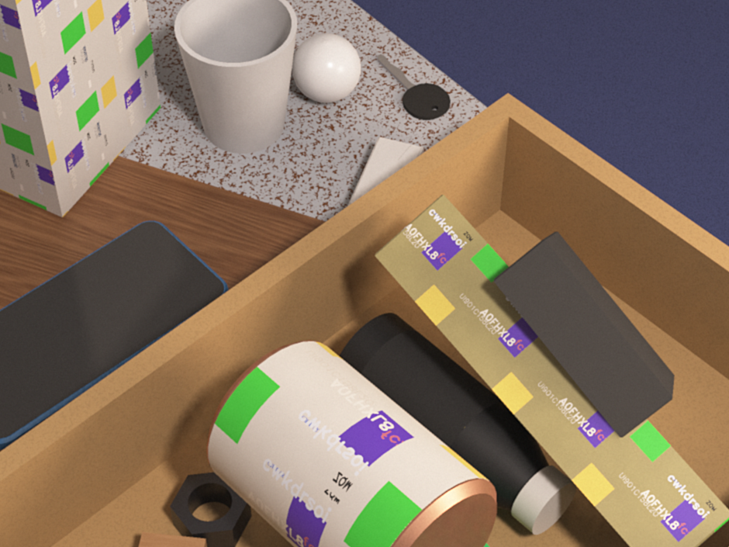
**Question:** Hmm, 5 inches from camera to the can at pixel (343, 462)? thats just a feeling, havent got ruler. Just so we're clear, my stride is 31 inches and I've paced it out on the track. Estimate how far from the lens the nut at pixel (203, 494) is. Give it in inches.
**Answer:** 30 inches

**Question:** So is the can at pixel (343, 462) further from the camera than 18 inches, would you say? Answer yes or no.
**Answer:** yes

